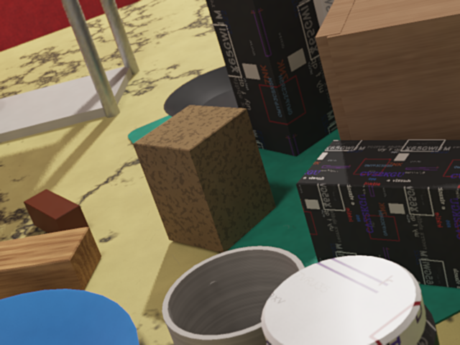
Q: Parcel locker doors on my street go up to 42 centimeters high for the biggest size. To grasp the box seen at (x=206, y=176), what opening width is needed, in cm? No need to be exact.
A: Around 10 centimeters.
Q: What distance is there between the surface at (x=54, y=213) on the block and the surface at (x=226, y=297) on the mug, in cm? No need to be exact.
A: Around 31 centimeters.
